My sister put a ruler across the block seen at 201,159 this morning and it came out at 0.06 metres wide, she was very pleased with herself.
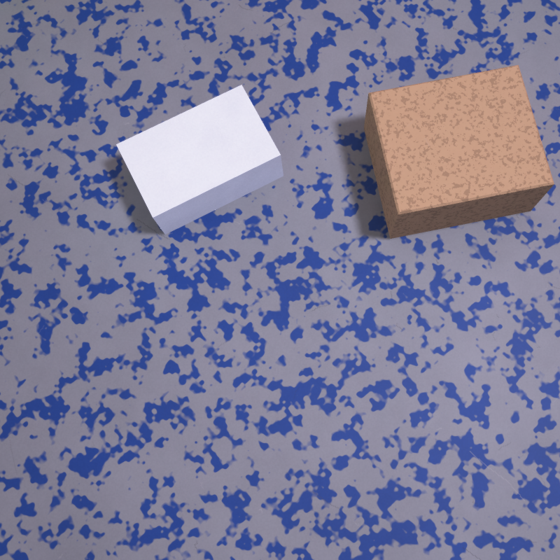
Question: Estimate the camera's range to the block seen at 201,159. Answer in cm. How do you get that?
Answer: True size = 6.0 cm (given)
Endpoints: (139, 190), (265, 128)
Size in pixels = √((265 - 139)² + (190 - 128)²) = 140 px
Focal length ≈ 700 px
Distance = focal length · true size / size in pixels = 700 · 6.0 / 140 = 30.0 cm
